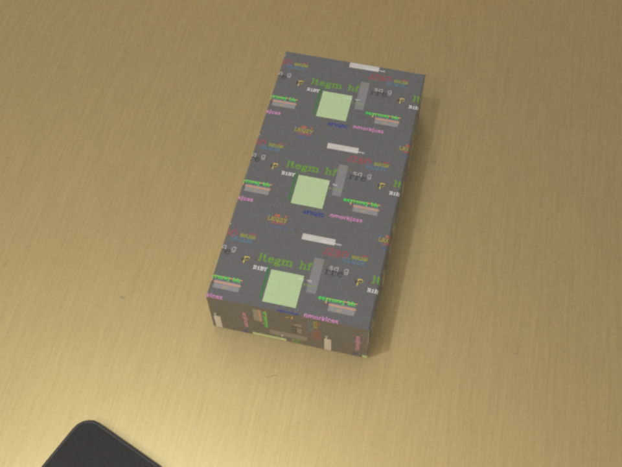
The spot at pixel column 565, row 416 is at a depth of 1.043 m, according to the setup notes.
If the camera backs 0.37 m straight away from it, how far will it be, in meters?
1.413
